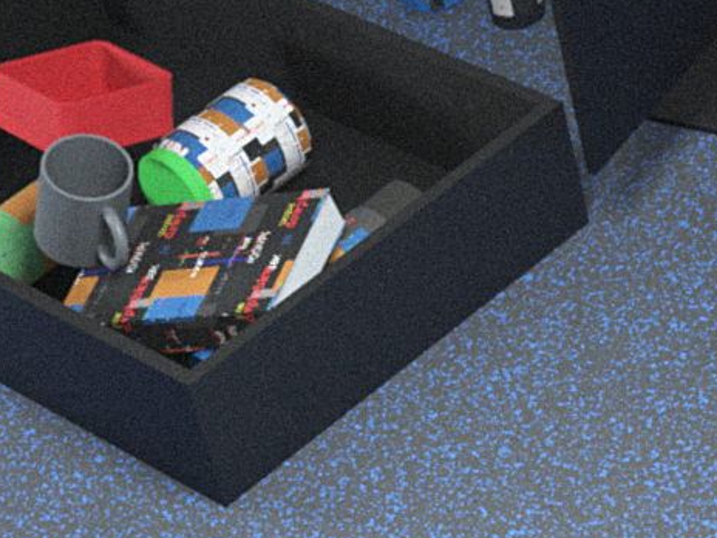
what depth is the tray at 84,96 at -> 3.2 m
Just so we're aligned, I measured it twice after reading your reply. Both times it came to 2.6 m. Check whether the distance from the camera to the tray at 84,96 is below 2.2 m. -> no
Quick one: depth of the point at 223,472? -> 2.3 m
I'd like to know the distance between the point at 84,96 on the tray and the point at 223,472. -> 0.4 m
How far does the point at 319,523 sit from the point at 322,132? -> 0.4 m
